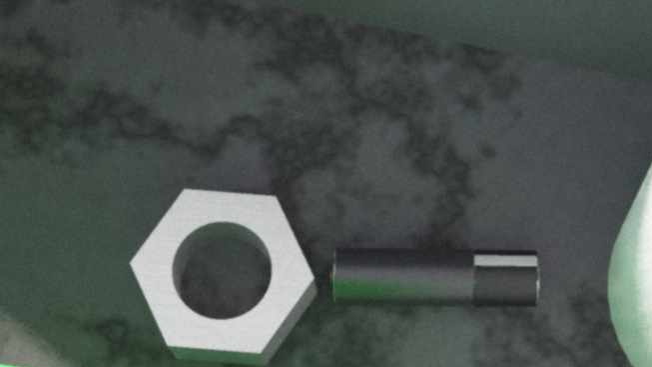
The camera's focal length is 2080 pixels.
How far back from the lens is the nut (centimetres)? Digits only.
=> 50.7
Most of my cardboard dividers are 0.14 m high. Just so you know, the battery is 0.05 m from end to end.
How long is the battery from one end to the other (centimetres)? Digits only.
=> 5
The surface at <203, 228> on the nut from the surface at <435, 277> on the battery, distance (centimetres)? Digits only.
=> 5.7
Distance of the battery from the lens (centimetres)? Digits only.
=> 50.1
